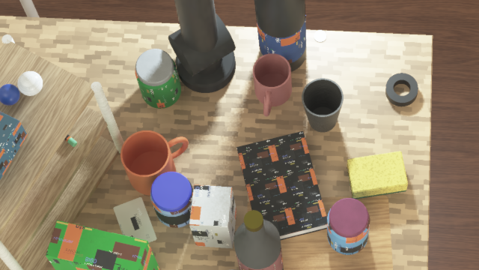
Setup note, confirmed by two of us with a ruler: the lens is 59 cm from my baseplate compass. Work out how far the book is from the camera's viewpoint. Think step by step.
True size: about 18.4 cm
Endpoints: (270, 139), (295, 236)
Size in the image = sqrt((295 - 270)^2 + (236 - 139)^2) = 100 px
Focal length: about 1310 px
Depth = focal length * true size / size in the image = 1310 * 18.4 / 100 = 241.0 cm
